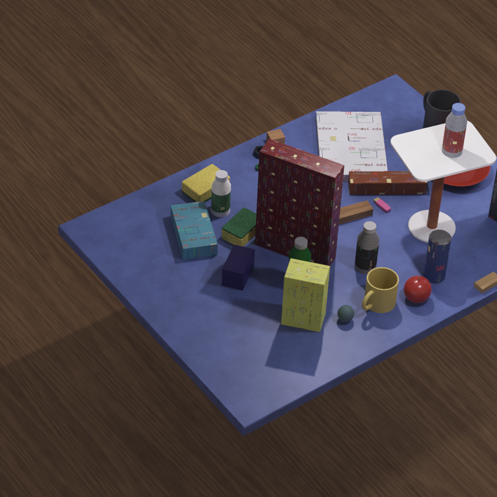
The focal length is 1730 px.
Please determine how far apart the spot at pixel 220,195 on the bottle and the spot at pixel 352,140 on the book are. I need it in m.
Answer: 0.44 m or so.
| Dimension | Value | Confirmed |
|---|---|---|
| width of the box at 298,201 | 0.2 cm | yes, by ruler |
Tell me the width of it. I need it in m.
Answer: 0.2 cm can't be right. It looks like about 0.2 m.
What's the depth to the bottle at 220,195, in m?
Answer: The depth is 4.25 m.
